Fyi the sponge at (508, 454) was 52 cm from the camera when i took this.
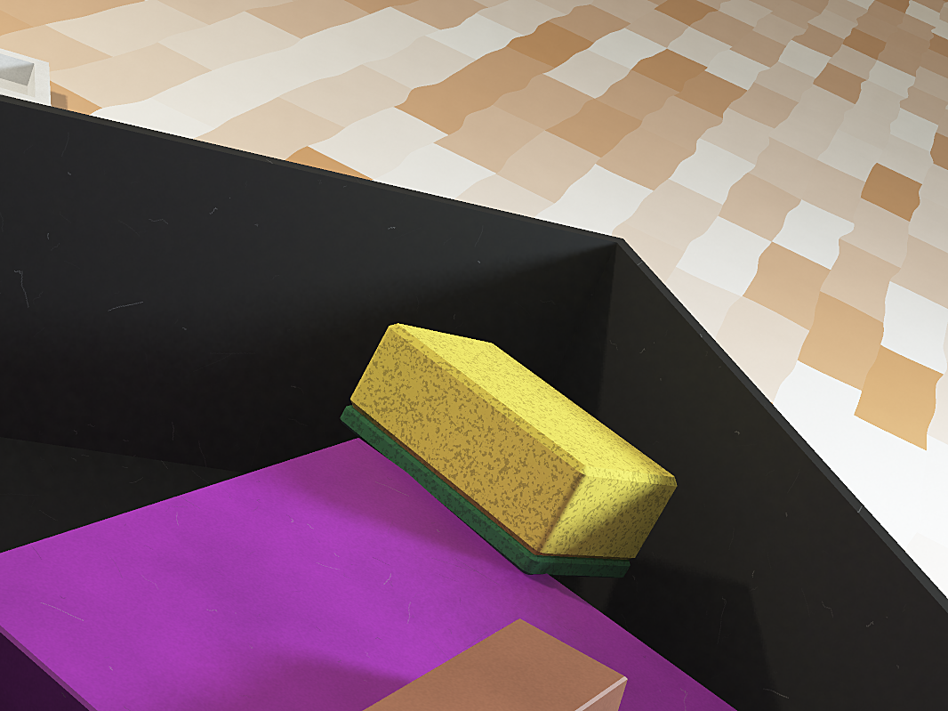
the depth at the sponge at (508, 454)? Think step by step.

Distance from the camera ~ 52.0 cm (your figure)
Answer: 52.0 cm
